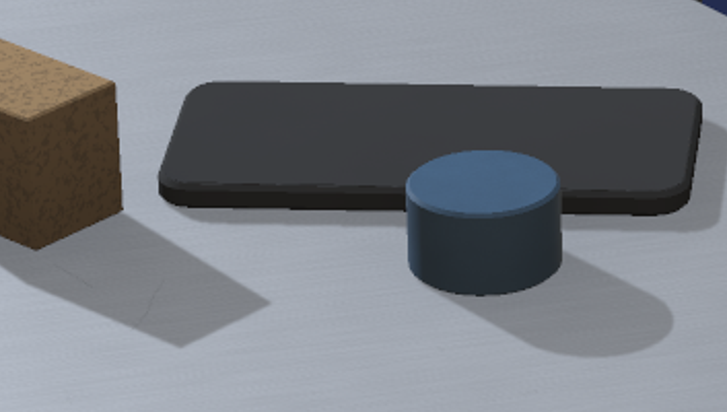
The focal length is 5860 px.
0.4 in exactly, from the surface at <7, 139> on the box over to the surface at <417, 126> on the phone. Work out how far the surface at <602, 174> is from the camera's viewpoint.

5.7 feet

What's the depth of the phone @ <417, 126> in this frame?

5.8 feet

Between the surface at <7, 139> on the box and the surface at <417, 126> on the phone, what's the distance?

That 0.4 in doesn't fit this picture. I'd estimate 0.4 feet.

